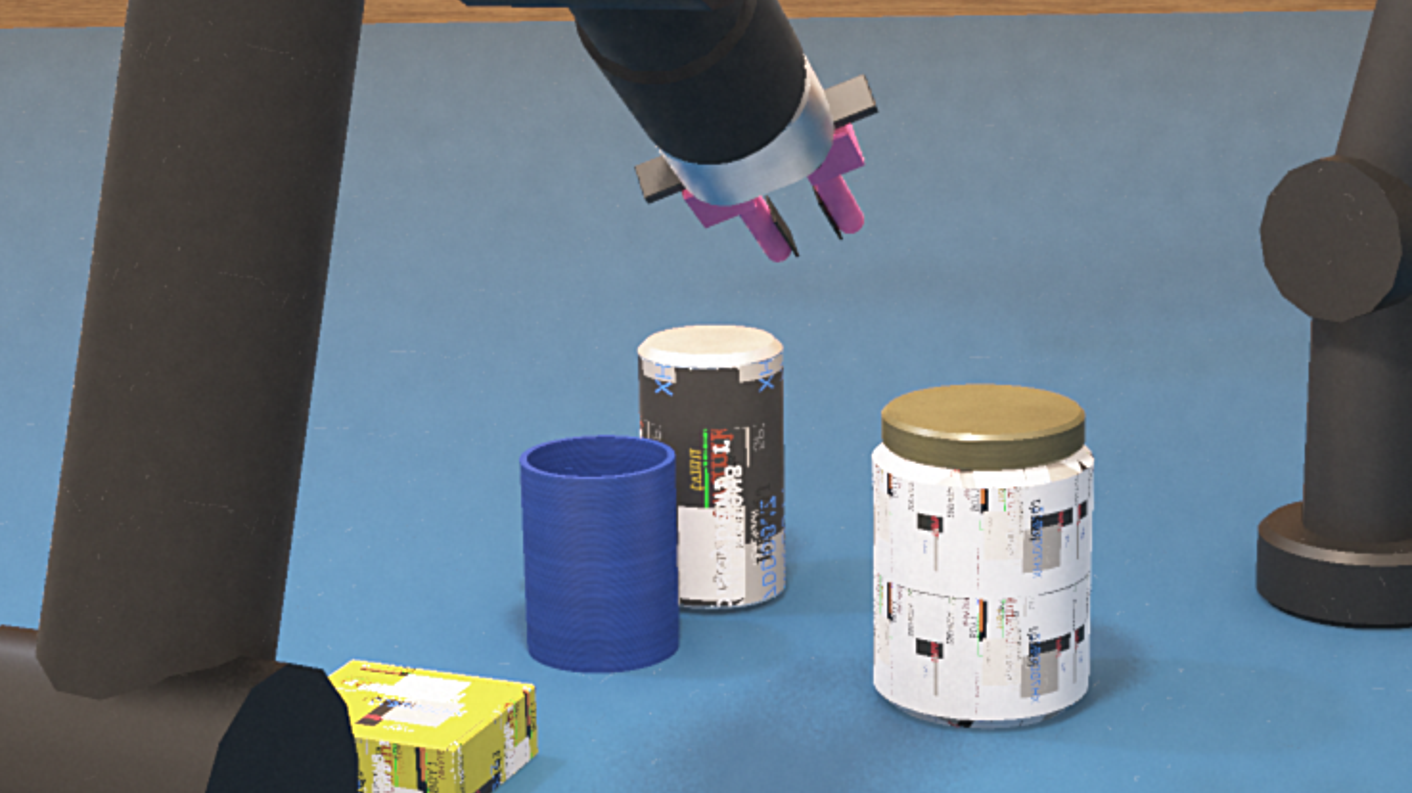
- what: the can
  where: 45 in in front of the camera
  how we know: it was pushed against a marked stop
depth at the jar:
39.4 in
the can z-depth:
45 in
